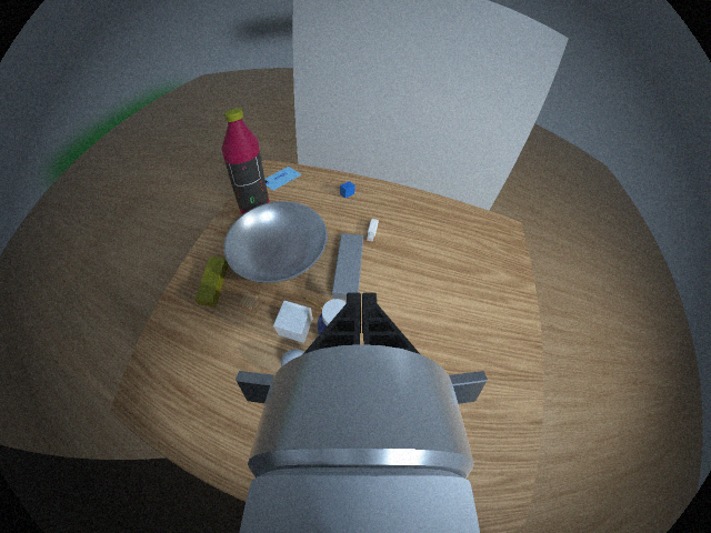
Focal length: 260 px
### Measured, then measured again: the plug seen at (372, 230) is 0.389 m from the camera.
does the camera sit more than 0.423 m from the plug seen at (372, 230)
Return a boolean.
false

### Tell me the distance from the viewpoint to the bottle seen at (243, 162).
0.318 m

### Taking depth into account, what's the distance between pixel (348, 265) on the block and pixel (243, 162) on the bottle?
0.21 m

